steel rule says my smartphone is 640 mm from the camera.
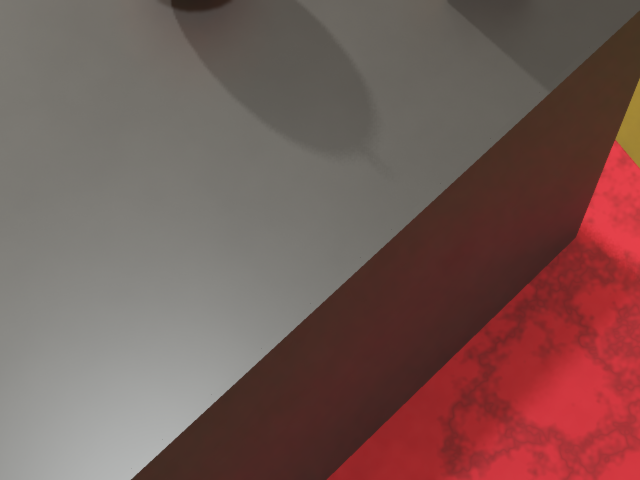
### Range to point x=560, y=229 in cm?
roughly 109.3 centimeters

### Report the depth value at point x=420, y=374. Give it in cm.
roughly 107.6 centimeters

